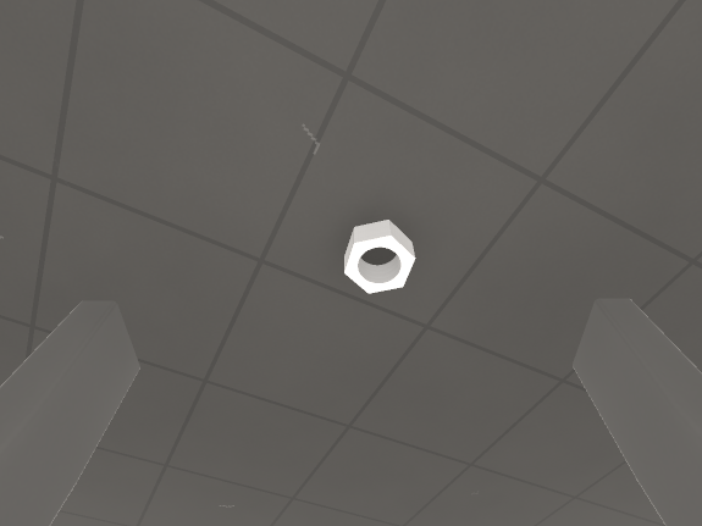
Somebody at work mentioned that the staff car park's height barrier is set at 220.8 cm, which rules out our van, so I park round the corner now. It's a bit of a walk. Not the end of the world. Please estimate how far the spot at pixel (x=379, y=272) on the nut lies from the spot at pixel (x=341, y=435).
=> roughly 7.6 cm
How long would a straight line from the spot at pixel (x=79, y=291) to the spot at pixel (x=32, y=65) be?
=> roughly 6 cm
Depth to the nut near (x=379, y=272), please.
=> Its depth is about 12.1 cm.
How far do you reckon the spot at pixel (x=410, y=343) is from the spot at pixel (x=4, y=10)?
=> Roughly 12.6 cm in a straight line.
